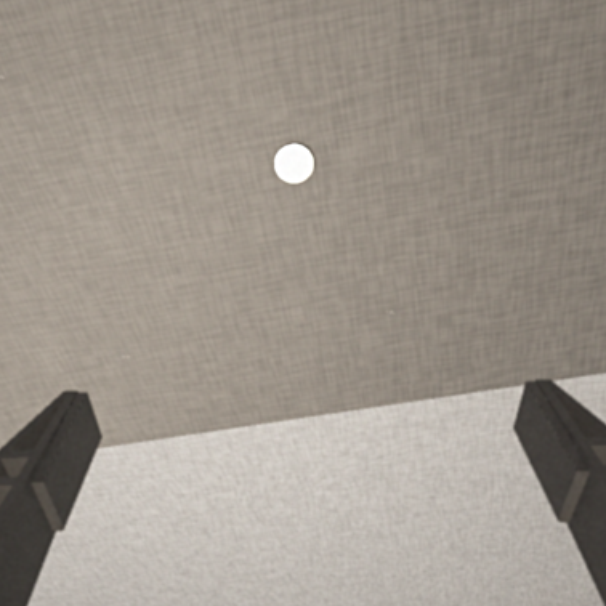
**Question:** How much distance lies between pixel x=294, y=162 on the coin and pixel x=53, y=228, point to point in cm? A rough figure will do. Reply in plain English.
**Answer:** approx 14 centimeters

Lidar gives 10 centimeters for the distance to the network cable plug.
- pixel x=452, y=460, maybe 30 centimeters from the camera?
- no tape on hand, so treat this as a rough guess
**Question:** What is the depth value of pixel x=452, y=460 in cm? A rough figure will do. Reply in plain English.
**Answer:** 141 centimeters from the camera.

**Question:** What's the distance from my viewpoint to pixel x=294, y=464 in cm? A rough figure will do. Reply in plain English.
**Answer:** About 141 centimeters.

